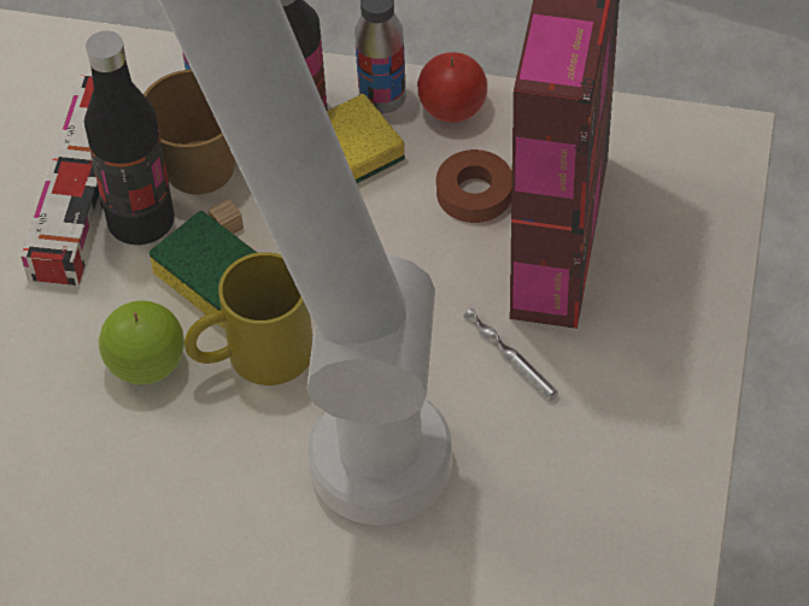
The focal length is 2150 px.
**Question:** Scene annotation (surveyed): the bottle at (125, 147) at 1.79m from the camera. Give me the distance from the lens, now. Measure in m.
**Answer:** Based on your figure, 1.79m.

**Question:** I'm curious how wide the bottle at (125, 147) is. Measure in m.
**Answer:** 0.06m wide.

